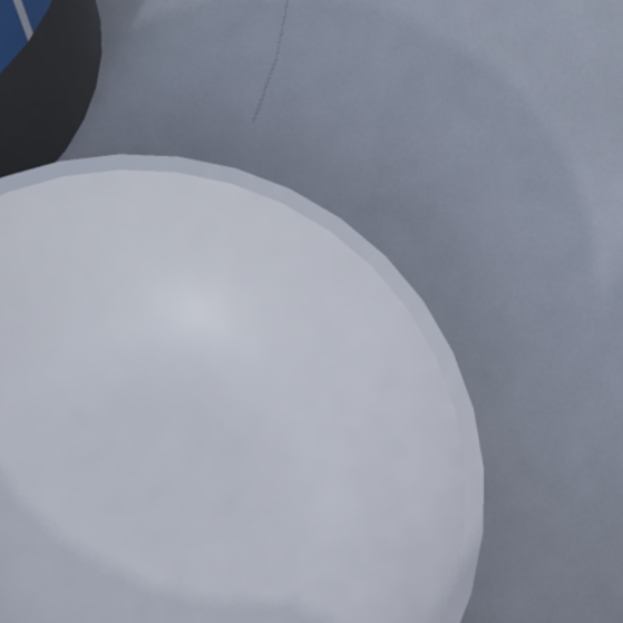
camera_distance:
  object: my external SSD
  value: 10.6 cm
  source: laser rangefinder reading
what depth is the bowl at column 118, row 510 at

Close to 25.2 cm.

